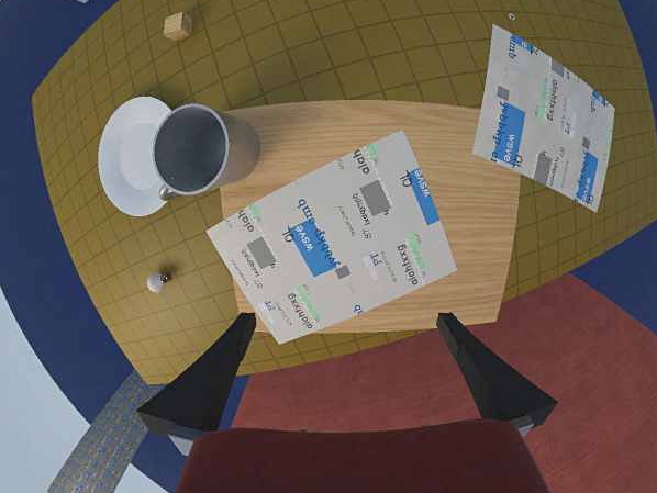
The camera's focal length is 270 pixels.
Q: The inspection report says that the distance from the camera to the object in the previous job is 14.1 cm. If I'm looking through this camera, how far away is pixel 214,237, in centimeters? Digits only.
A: 36.6
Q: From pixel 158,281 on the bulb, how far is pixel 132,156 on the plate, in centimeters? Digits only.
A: 19.7
